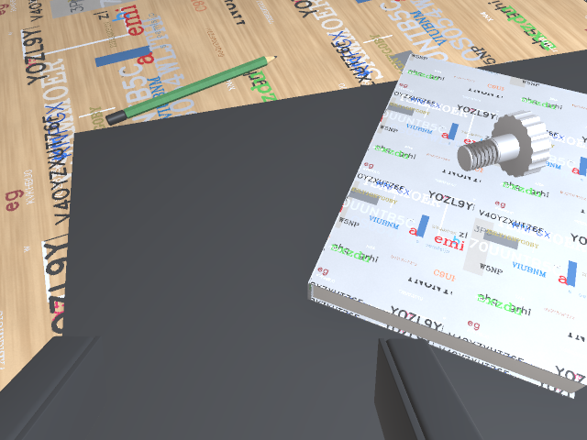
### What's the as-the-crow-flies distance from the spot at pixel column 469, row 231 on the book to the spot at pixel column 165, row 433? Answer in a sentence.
As the crow flies, the spot at pixel column 469, row 231 on the book to the spot at pixel column 165, row 433 is 19.6 centimetres.

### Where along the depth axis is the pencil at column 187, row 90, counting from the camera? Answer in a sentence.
The range from the camera to the pencil at column 187, row 90 is 36.9 centimetres.

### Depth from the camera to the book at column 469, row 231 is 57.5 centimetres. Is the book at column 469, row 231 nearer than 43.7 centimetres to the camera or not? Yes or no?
no

